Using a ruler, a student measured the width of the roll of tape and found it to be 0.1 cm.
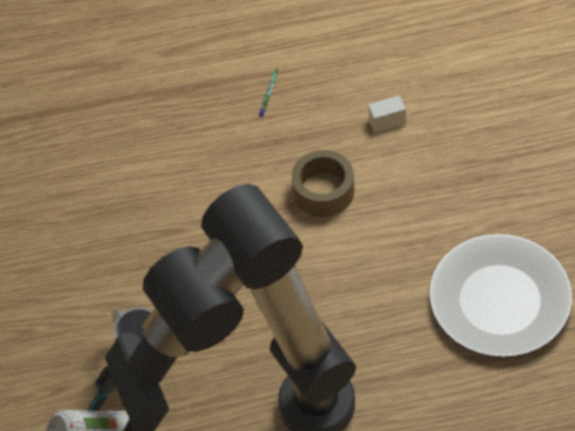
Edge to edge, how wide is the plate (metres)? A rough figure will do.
About 0.2 m.
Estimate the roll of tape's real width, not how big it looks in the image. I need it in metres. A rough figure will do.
Roughly 0.1 m. The 0.1 cm figure must have the wrong number or unit.
